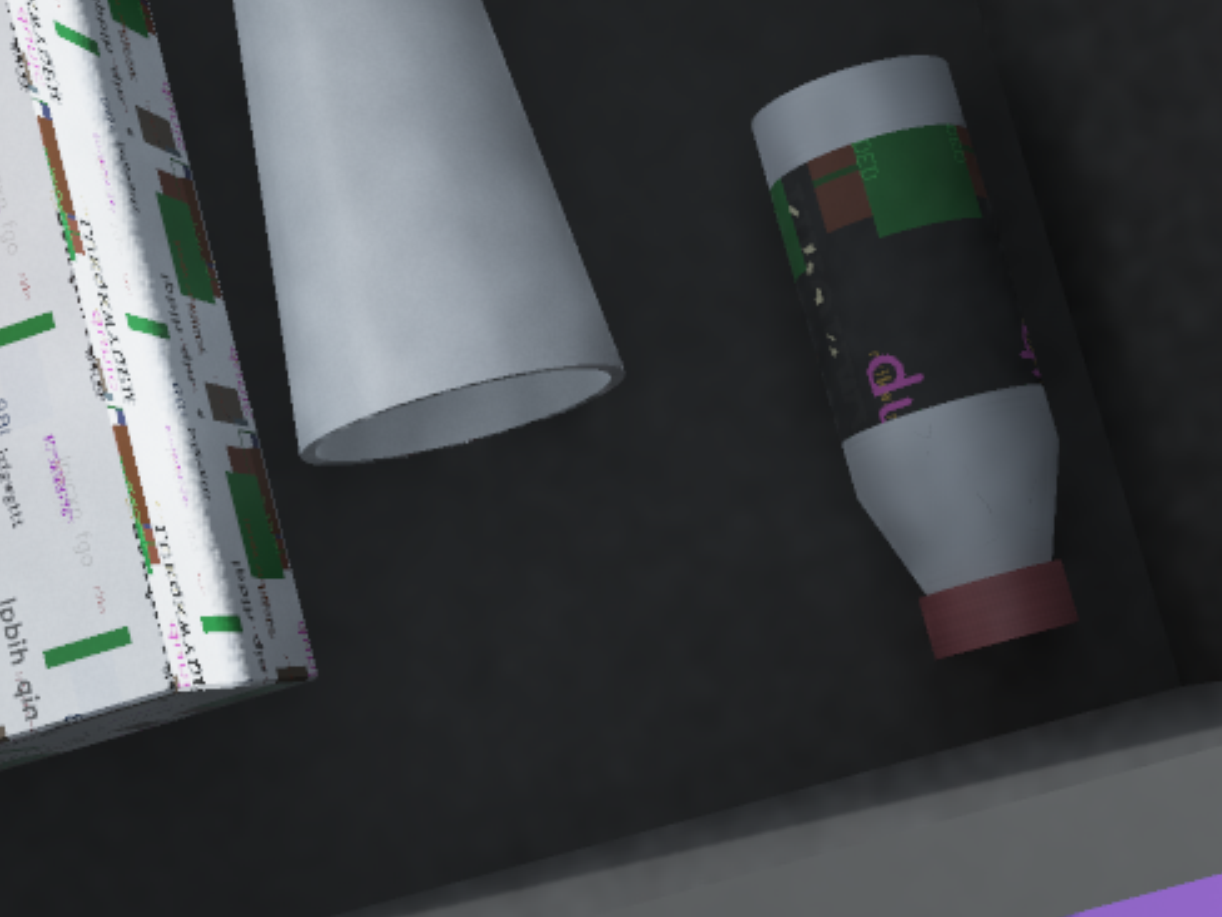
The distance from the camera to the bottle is 43.2 centimeters.
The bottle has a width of 4.2 centimeters.
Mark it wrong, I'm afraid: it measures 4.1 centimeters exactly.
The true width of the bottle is 4.1 centimeters.
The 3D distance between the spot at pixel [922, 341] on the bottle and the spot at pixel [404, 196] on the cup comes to 10.5 centimeters.
